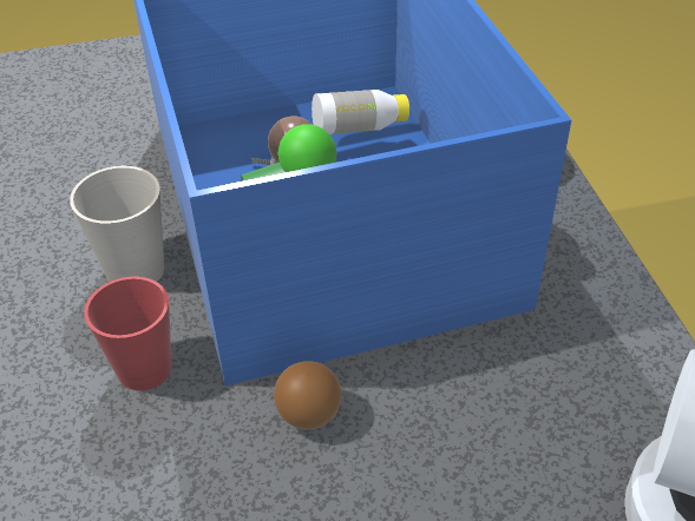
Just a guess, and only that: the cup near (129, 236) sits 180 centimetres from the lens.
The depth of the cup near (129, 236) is 81.6 centimetres.
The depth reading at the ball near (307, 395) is 72 centimetres.
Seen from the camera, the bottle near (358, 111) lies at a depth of 97 centimetres.
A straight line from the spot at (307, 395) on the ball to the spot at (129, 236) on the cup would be 23.3 centimetres long.
